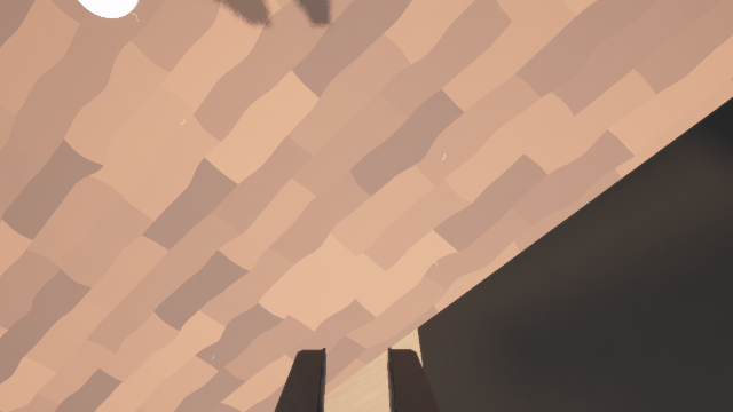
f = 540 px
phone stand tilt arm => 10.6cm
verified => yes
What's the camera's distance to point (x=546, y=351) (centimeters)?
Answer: Approx. 59.8cm.
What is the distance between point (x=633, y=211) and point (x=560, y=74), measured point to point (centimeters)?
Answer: Approx. 50.9cm.
